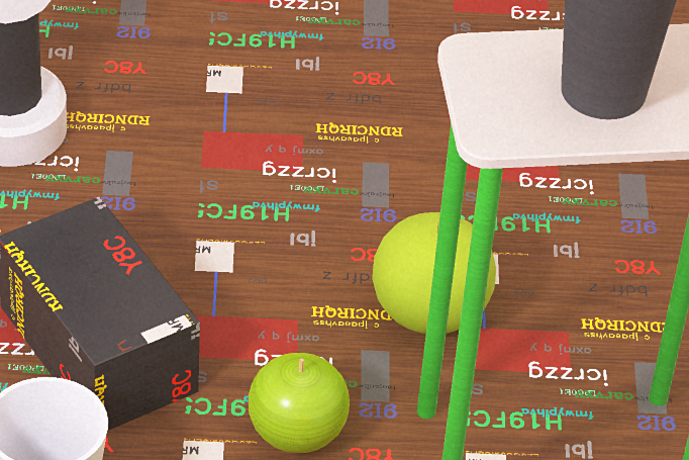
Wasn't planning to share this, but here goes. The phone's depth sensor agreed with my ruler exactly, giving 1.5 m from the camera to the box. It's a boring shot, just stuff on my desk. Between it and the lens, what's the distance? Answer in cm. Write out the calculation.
Depth ≈ 150.0 cm (as stated)
There's nothing to calculate: the depth is 150.0 cm.
